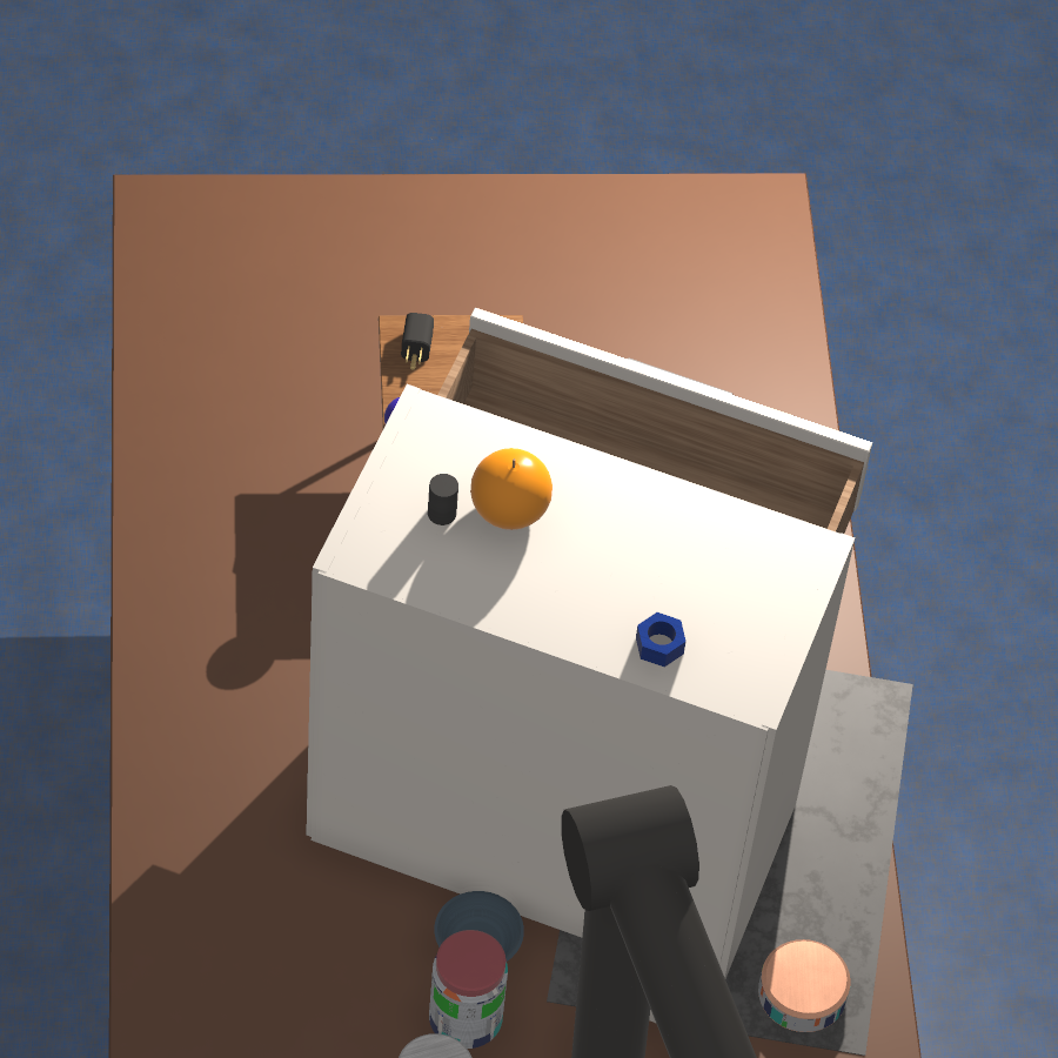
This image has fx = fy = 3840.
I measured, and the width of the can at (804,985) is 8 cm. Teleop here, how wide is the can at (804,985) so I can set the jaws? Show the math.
Actual size ≈ 8.0 cm (from the question)
So the width is 8.0 cm.
